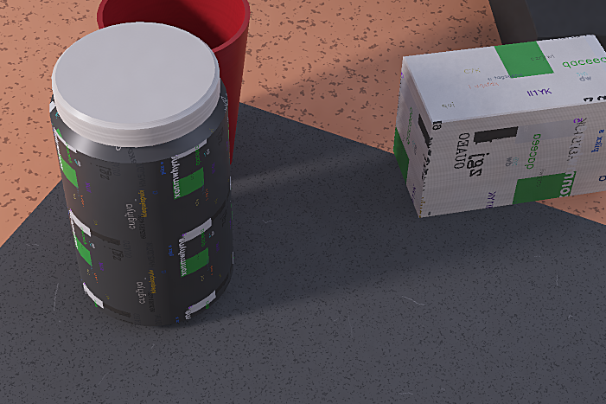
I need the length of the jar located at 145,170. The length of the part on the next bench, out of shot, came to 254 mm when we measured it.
Probably 164 mm.
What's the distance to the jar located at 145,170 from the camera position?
Approximately 515 mm.
